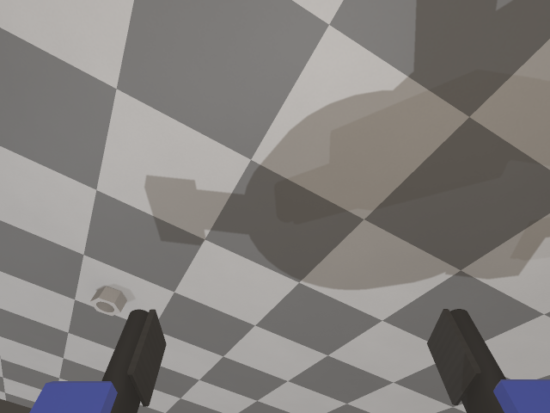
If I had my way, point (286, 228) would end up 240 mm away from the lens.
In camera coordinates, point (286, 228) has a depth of 146 mm.
